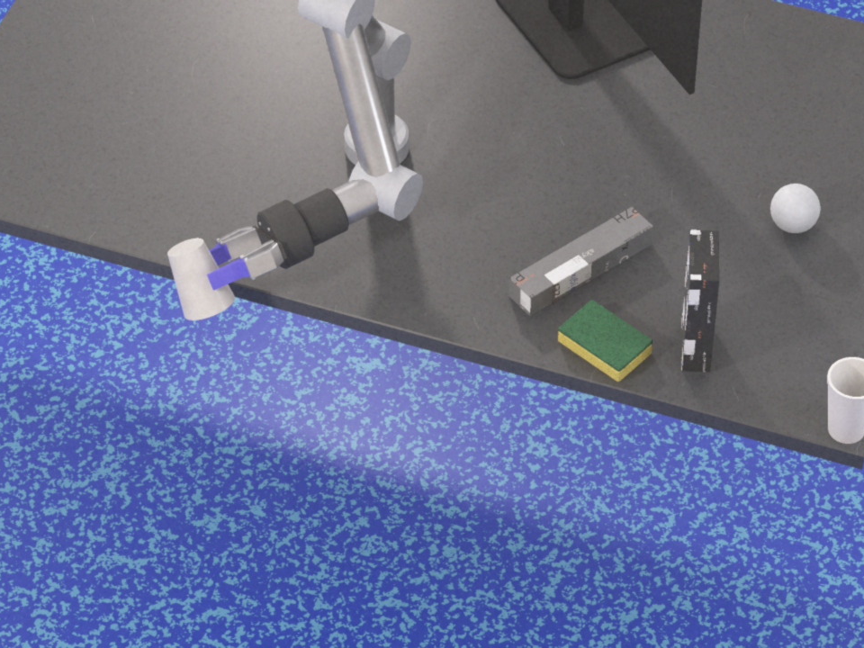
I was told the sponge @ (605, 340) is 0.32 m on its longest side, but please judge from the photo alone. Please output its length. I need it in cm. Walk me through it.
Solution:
Depth ≈ 387.1 cm
Edge pixels: (570, 316), (639, 363)
Apparent size = √((639 - 570)² + (363 - 316)²) = 83 px
Focal length ≈ 2980 px
Real size = depth × apparent size / focal length = 387.1 × 83 / 2980 = 10.8 cm
